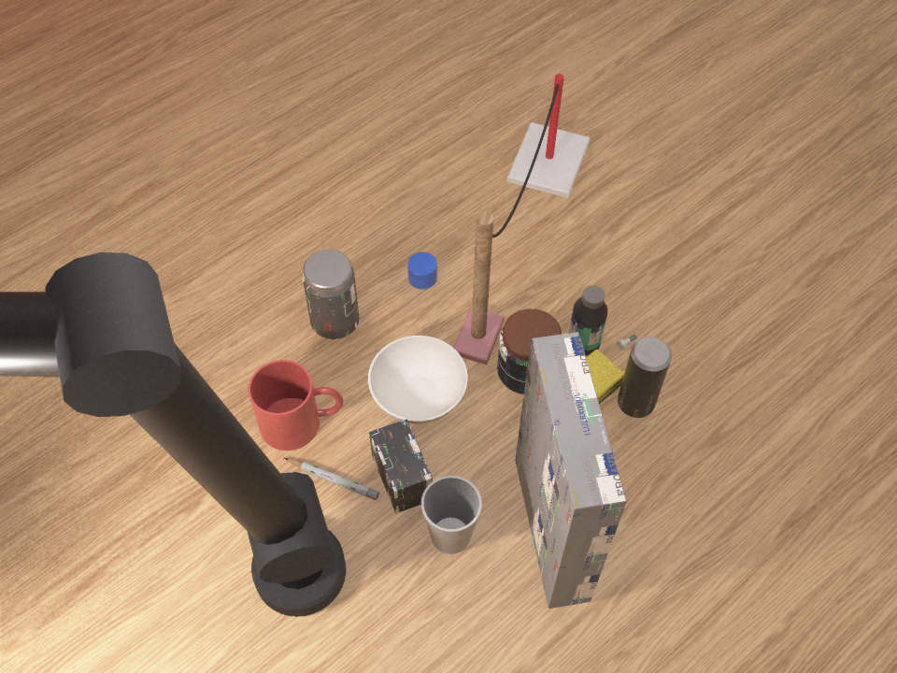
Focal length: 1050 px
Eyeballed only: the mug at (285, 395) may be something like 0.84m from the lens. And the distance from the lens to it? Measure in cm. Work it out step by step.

Real span ≈ 11.4 cm
Edge pixels: (255, 373), (317, 430)
Apparent span = sqrt((317 - 255)^2 + (430 - 373)^2) = 84 px
Depth = focal length * real span / apparent span = 1050 * 11.4 / 84 = 142.5 cm
